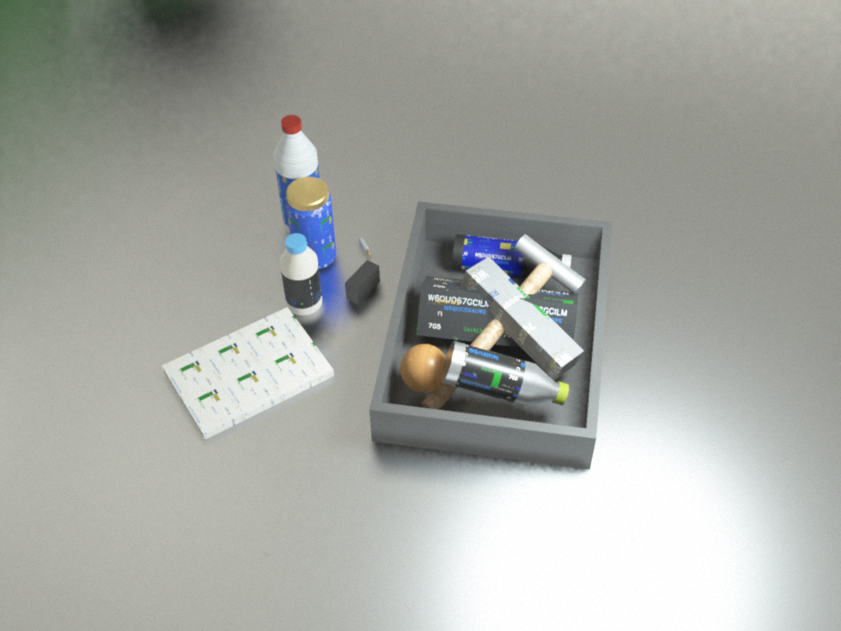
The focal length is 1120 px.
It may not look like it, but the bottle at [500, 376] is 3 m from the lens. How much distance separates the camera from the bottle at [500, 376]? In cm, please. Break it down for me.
Depth = 300.0 cm (from the question)
So the depth is 300.0 cm.
